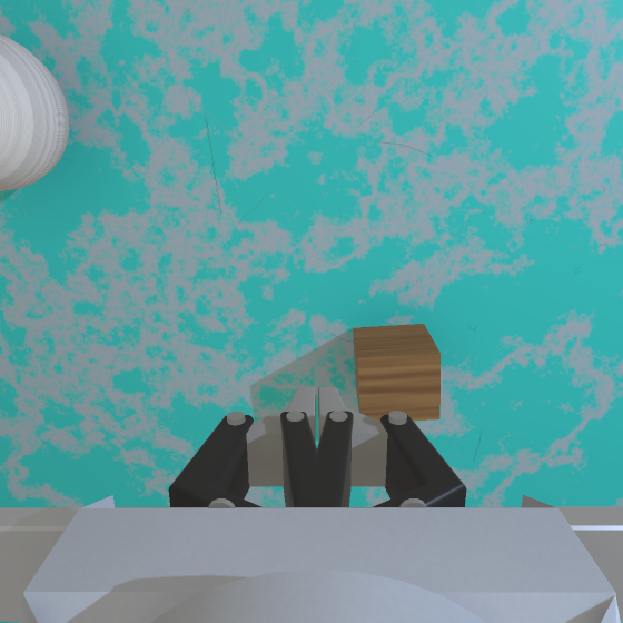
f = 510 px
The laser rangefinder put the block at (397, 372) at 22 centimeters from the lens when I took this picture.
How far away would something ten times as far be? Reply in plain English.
Going by the figure you gave, it's 220 centimeters.
